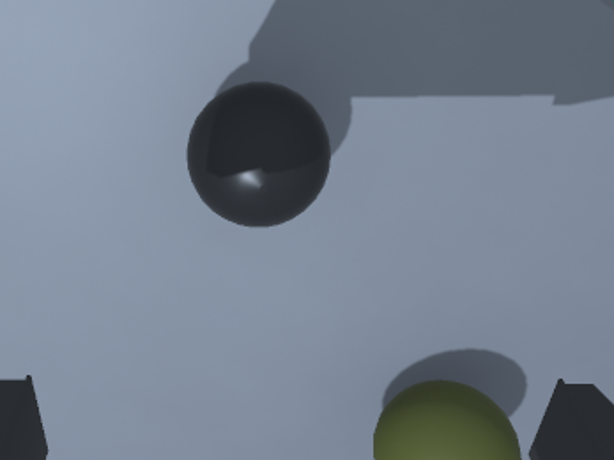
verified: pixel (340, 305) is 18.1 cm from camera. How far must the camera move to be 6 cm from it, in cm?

That would be 12.1 cm.

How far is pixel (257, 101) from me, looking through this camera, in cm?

12.3 cm from the camera.

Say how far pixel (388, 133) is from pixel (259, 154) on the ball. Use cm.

Straight line: 4.6 cm.

